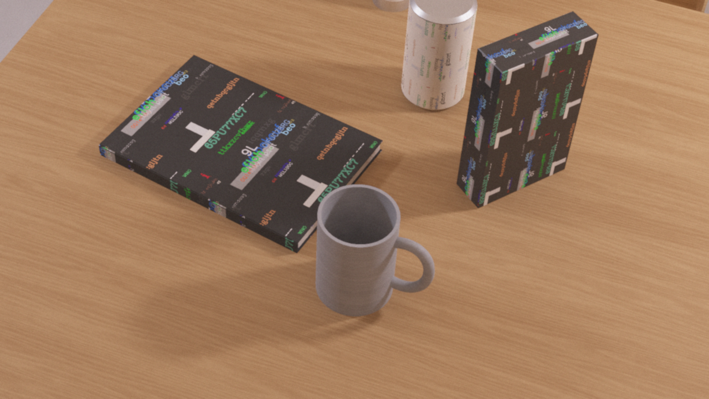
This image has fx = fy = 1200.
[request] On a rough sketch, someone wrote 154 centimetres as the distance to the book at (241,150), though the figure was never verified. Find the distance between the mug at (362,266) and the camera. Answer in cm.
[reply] 100.1
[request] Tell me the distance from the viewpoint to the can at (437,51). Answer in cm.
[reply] 116.6
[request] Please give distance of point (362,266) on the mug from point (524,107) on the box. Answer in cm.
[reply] 21.1
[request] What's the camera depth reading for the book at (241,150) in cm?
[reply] 116.2
